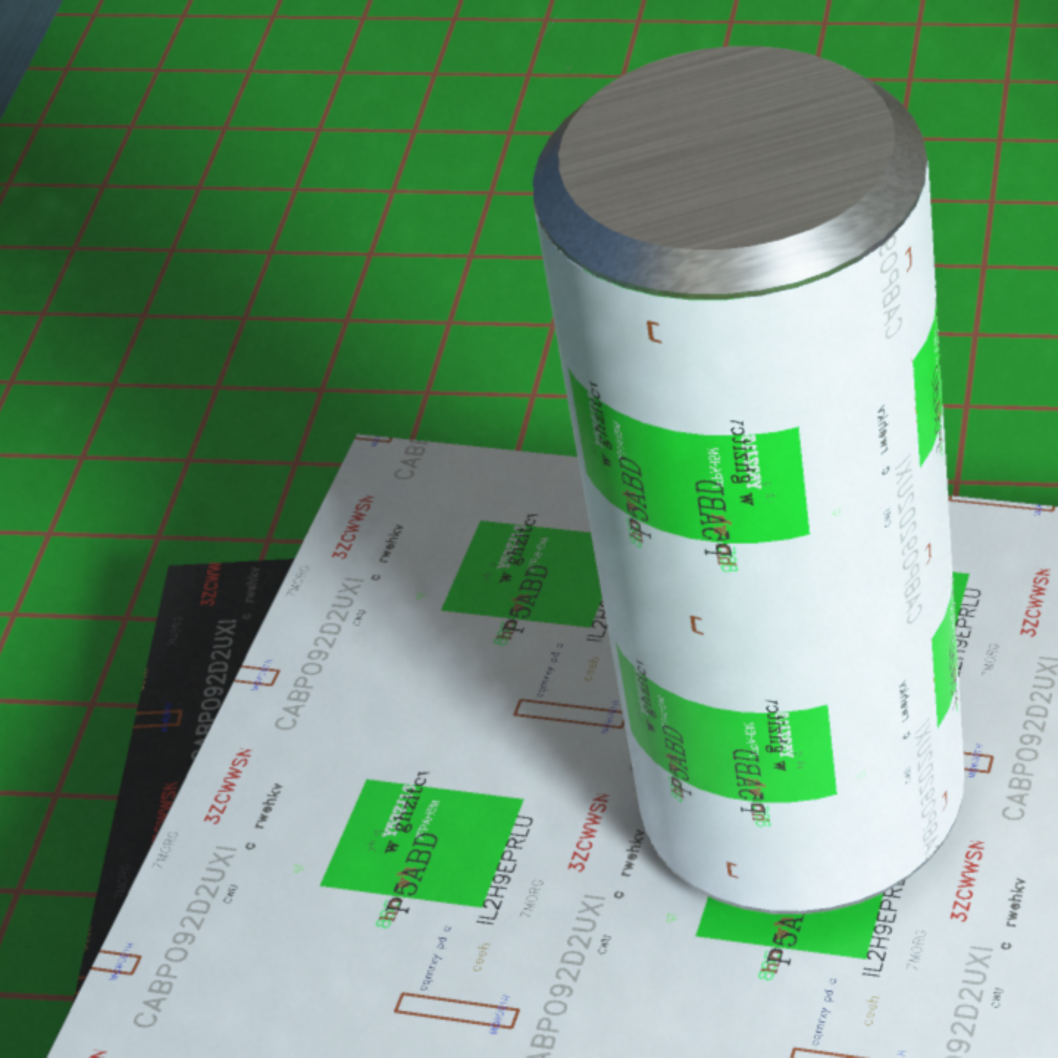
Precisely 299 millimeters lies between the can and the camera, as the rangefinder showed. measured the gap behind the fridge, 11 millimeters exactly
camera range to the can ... 299 millimeters
